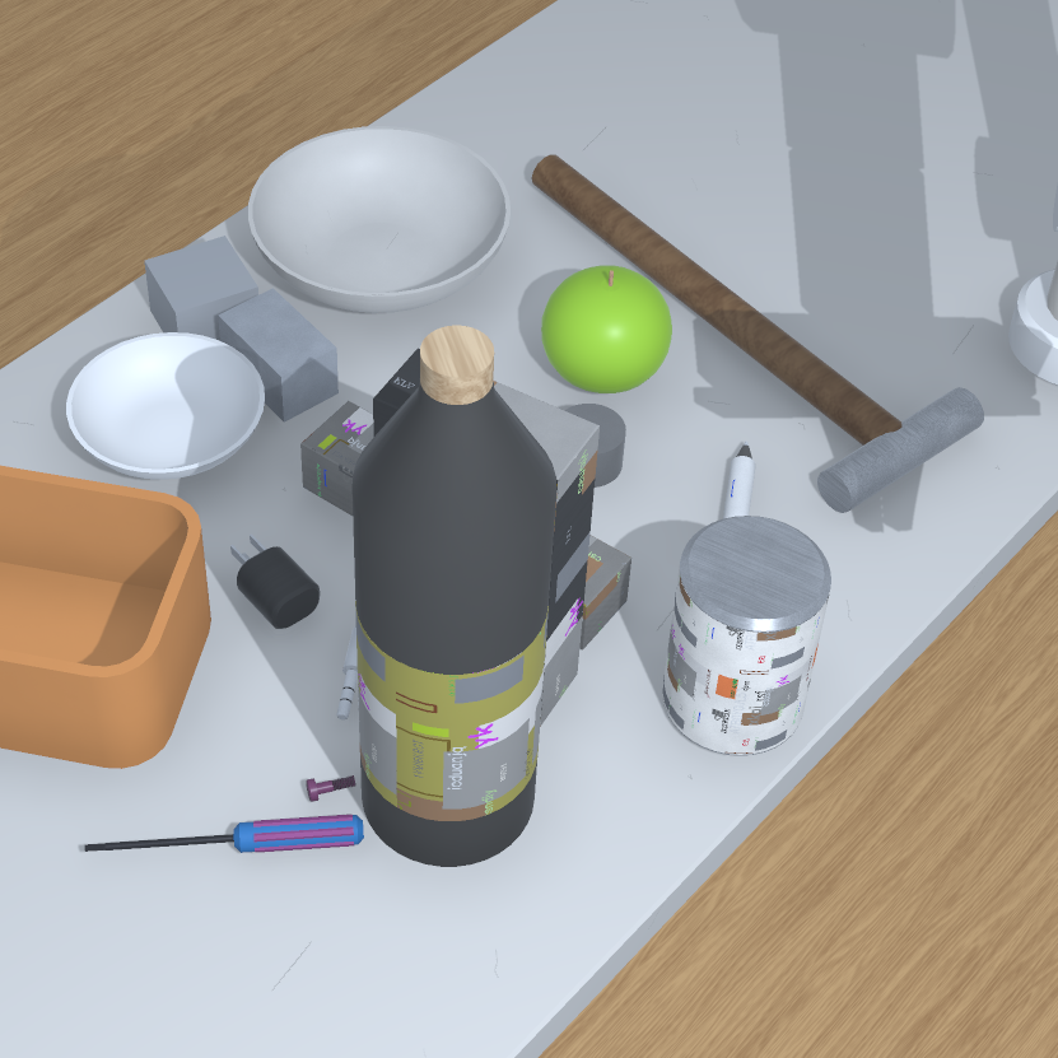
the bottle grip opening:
85 mm.
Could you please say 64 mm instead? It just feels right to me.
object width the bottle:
85 mm.
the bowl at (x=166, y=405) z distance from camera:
1267 mm.
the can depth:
1023 mm.
